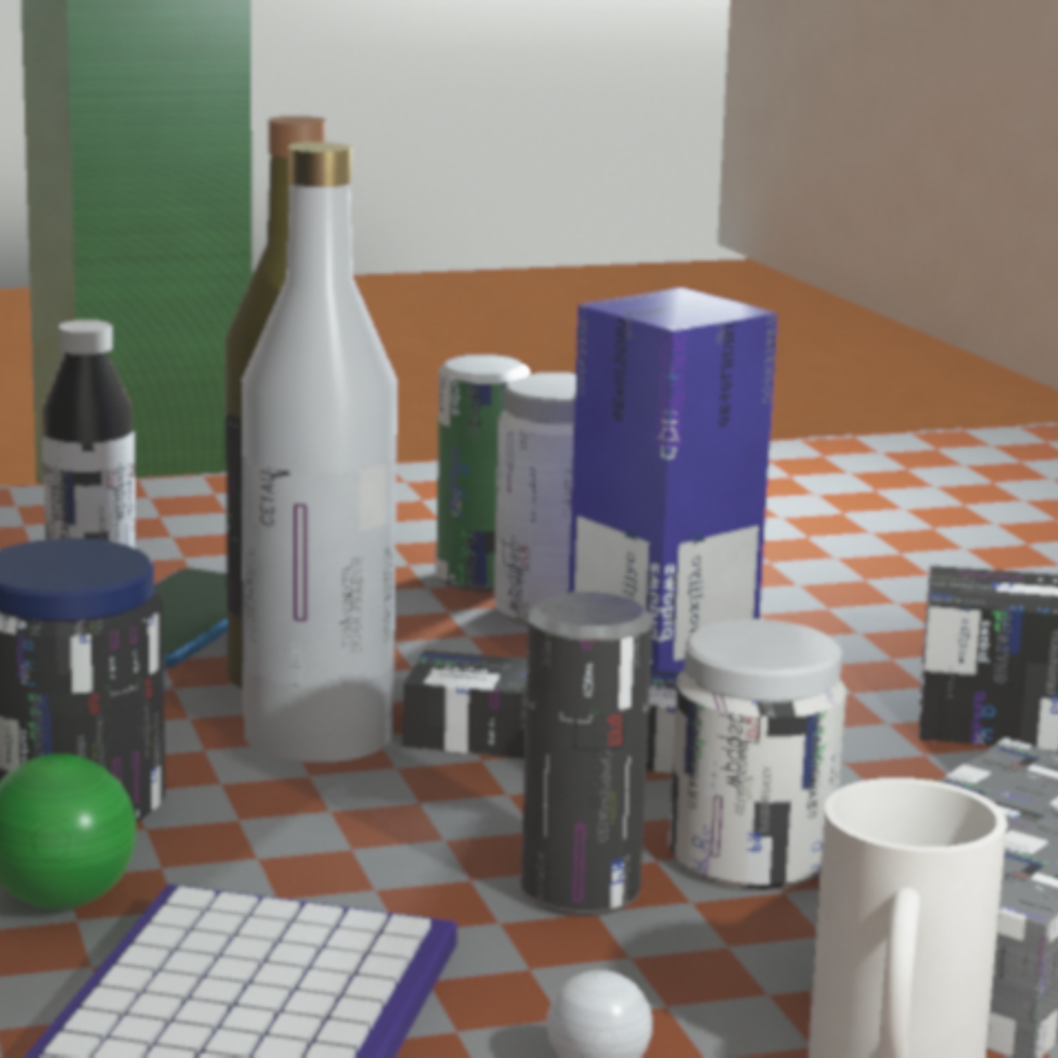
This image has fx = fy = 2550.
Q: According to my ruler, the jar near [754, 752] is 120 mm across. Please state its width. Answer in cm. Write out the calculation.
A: Physical span = 12.0 cm, as given
There's nothing to calculate: the width is 12.0 cm.
